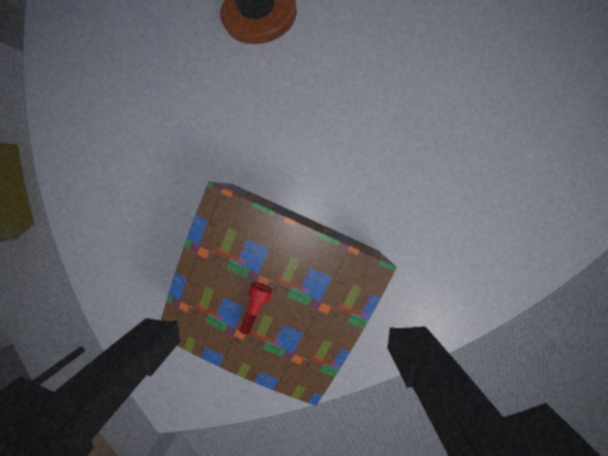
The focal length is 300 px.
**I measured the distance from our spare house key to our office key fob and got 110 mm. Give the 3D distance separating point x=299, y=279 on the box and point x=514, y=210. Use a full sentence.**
The segment joining point x=299, y=279 on the box and point x=514, y=210 has a length of 283 mm.

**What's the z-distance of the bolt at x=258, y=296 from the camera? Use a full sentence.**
In camera coordinates, the bolt at x=258, y=296 has a depth of 230 mm.

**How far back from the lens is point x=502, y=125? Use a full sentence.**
The distance from the camera to point x=502, y=125 is 296 mm.

